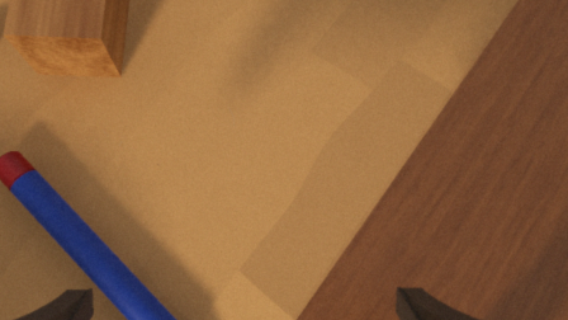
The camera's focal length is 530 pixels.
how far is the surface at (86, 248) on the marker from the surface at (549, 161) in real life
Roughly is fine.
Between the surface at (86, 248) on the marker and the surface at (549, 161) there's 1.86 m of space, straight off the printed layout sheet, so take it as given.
The 3D distance between the surface at (86, 248) on the marker and the surface at (549, 161) comes to 1.86 m.
